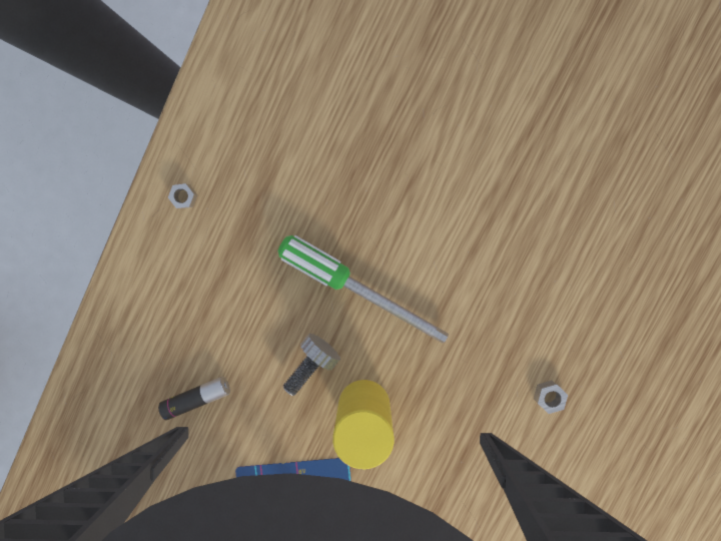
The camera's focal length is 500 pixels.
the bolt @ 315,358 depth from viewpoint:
34 centimeters
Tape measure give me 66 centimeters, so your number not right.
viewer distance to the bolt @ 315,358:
66 centimeters
